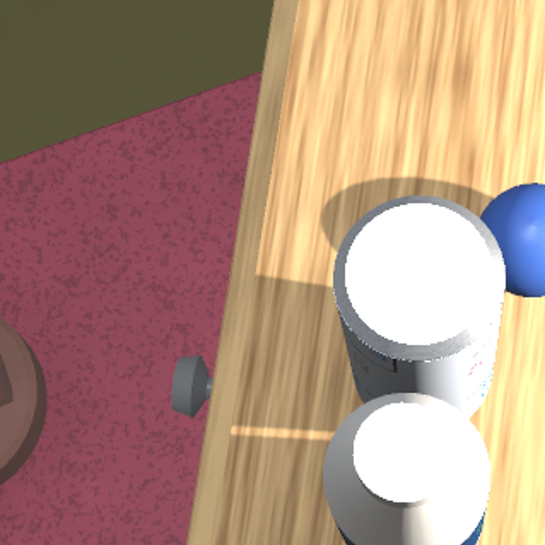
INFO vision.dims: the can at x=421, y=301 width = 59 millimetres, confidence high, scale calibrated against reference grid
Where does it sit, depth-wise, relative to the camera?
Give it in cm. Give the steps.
Physical size ≈ 5.9 cm (given)
Edge pixels: (334, 290), (500, 314)
Size in pixels = √((500 - 334)² + (314 - 290)²) = 168 px
Focal length ≈ 1680 px
Distance = focal length × physical size / size in pixels = 1680 × 5.9 / 168 = 59.0 cm
